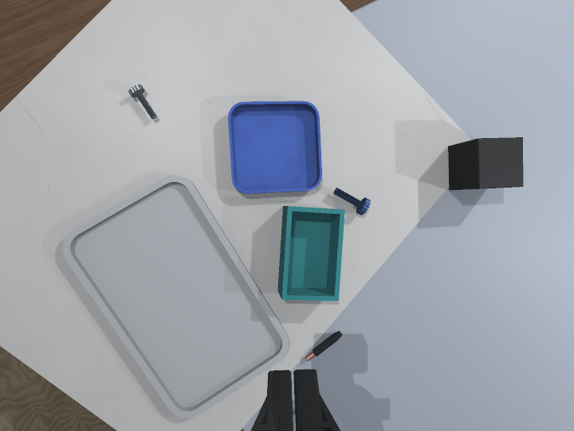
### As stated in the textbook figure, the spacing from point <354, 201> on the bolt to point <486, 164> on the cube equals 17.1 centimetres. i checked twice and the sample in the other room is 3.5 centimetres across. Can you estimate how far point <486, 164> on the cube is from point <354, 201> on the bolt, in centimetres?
17.1 centimetres.

